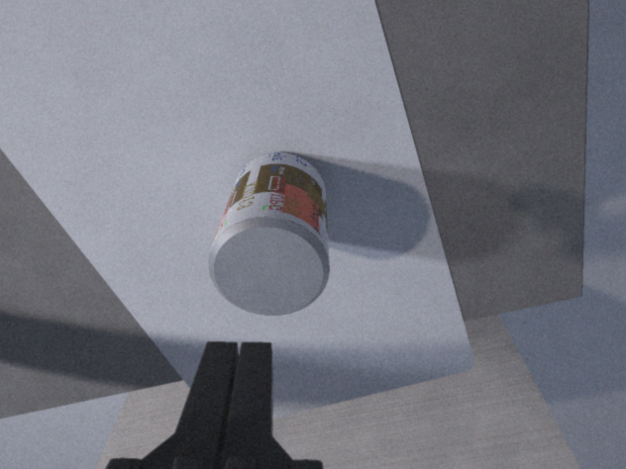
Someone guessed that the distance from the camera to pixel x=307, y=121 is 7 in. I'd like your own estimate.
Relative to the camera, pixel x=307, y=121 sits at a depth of 13 in.
